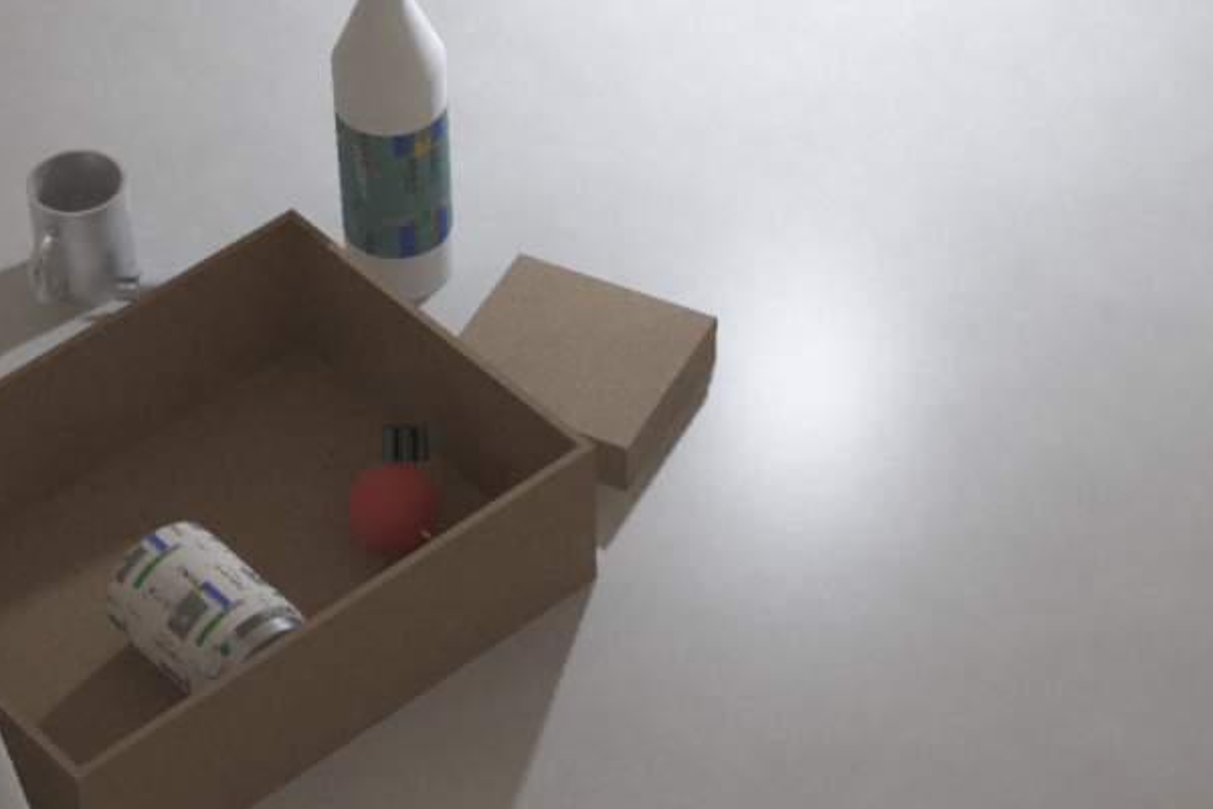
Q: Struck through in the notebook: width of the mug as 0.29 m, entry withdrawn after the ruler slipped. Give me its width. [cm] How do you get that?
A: Distance from the camera ≈ 260.7 cm
Endpoints: (34, 228), (133, 226)
Span in the image = sqrt((133 - 34)^2 + (228 - 226)^2) = 99 px
Focal length ≈ 3820 px
True span = distance from the camera * span in the image / focal length = 260.7 * 99 / 3820 = 6.8 cm
